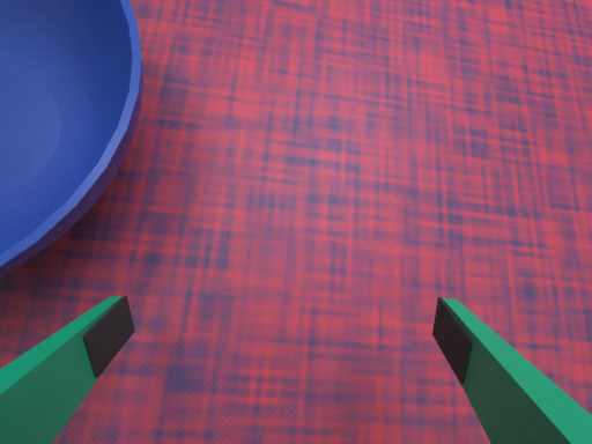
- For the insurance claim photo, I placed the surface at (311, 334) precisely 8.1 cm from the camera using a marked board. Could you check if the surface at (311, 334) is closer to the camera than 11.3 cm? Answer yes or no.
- Yes
